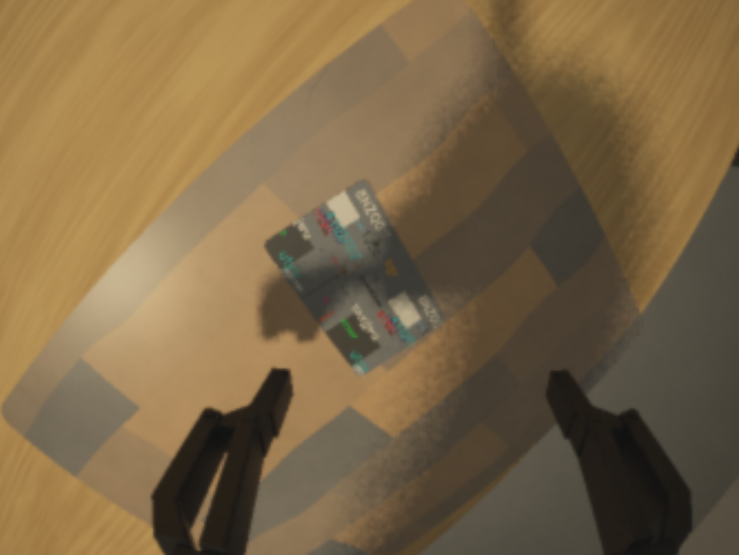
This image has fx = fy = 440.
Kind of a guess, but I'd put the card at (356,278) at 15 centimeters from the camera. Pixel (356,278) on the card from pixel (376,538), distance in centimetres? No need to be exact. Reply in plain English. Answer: Just about 20 centimeters.
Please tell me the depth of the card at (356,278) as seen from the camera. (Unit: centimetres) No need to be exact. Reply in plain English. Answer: 20 centimeters.
